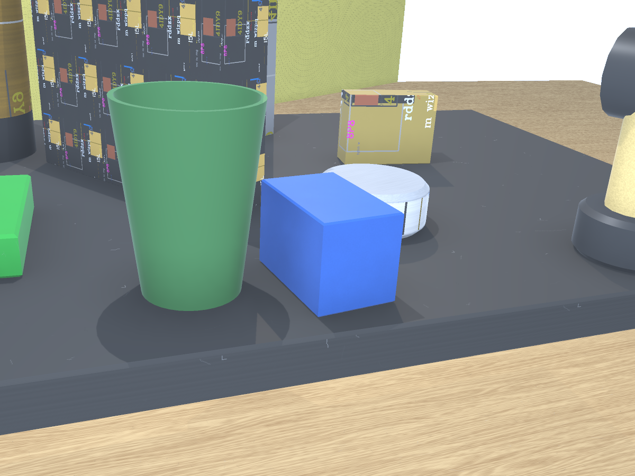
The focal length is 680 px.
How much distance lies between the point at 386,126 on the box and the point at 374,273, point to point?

About 30.4cm

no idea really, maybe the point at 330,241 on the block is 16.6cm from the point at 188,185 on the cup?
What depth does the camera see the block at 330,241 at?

About 36.6cm

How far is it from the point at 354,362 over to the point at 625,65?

About 26cm

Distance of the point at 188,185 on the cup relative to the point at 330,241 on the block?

About 8.1cm

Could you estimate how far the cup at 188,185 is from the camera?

About 34.5cm

